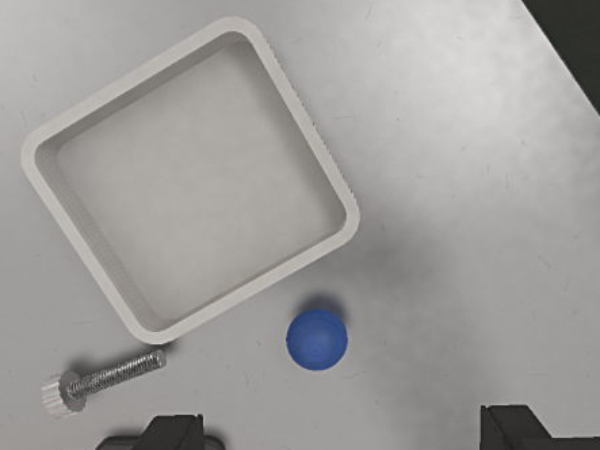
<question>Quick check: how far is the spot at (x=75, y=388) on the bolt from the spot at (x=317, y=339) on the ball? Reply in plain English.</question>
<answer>Roughly 135 mm in a straight line.</answer>
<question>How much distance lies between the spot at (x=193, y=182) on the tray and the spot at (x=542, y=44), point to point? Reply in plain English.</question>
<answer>About 195 mm.</answer>
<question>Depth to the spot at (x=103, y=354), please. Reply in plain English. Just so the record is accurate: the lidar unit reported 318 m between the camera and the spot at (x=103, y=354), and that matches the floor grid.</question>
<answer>I think there's been a mix-up: it looks like 318 mm, not 318 m.</answer>
